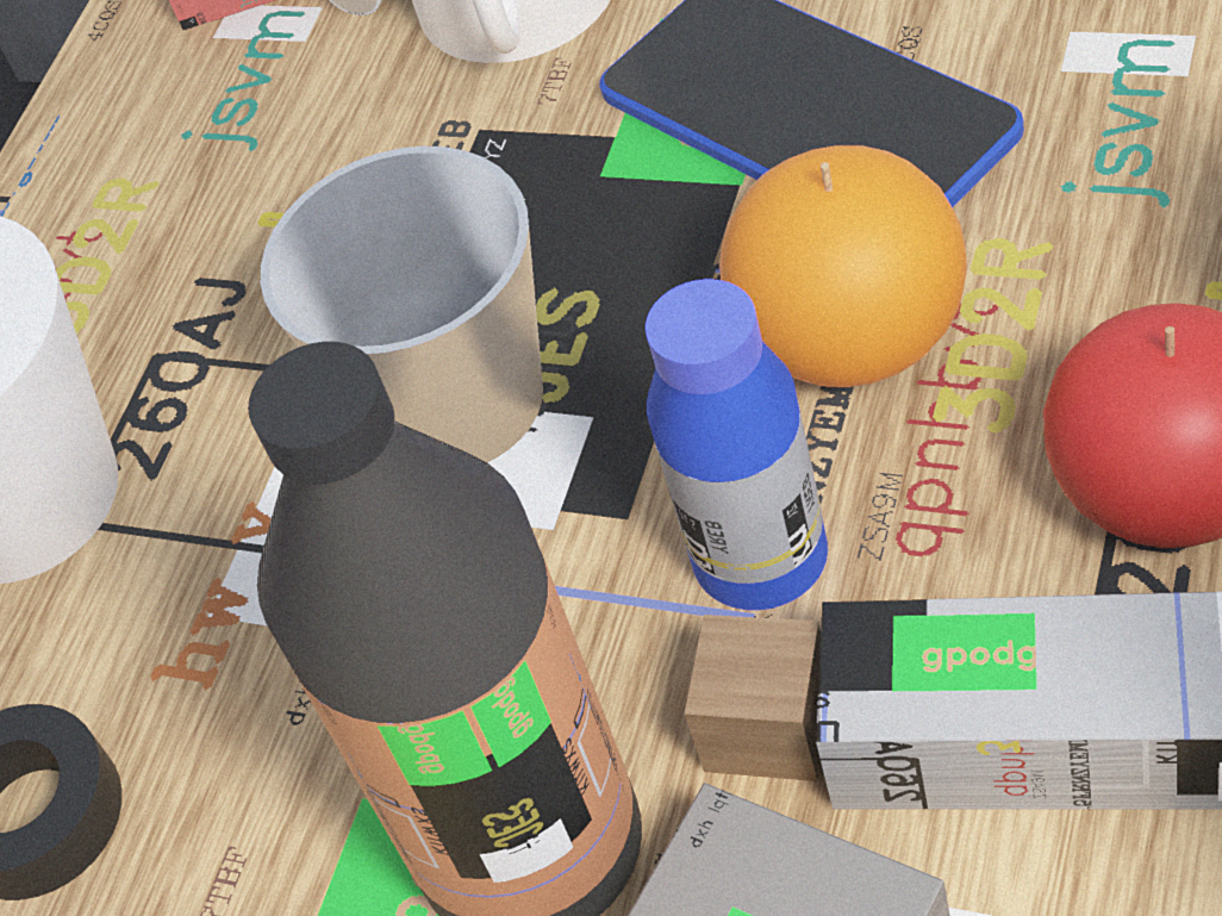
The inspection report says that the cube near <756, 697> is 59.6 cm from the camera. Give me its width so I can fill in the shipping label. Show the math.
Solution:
Depth: about 59.6 cm, as given
Opposite edges: (688, 693), (817, 701)
Size in pixels = sqrt((817 - 688)^2 + (701 - 693)^2) = 129 px
Focal length: about 2190 px
Physical size = depth * size in pixels / focal length = 59.6 * 129 / 2190 = 3.5 cm
